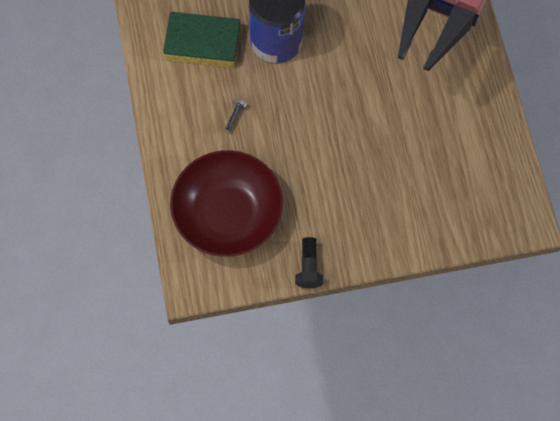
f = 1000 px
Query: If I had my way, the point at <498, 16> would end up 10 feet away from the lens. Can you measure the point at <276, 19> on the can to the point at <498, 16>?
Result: 3.8 feet
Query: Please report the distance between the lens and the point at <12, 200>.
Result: 7.2 feet
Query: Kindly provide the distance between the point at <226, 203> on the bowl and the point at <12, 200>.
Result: 3.2 feet
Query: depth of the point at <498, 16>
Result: 7.7 feet
